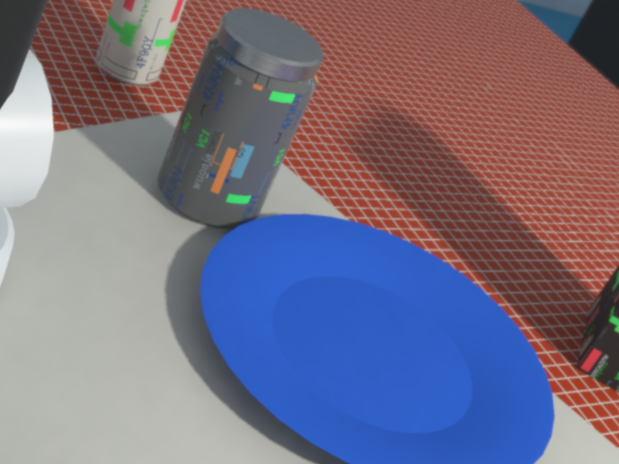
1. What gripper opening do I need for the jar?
7 centimeters.
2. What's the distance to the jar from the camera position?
65 centimeters.
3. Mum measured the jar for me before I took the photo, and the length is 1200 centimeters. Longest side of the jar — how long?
It looks closer to 15 centimeters, so I'd double-check that 1200 centimeters.
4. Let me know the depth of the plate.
65 centimeters.
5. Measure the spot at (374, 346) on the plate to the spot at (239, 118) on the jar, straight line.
17 centimeters.
